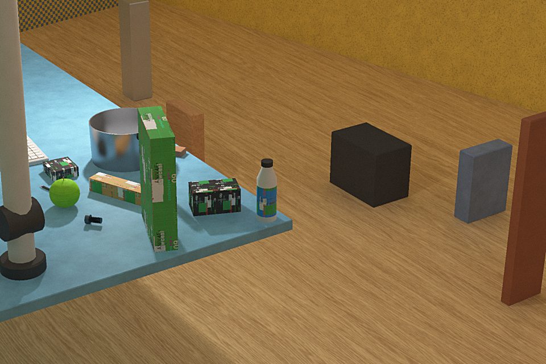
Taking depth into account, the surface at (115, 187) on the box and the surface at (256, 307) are 1.16 m apart.
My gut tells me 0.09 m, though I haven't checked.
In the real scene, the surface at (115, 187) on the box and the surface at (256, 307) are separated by 1.16 m, point to point.
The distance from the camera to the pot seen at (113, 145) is 3.13 m.
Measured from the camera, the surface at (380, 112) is 5.71 m away.
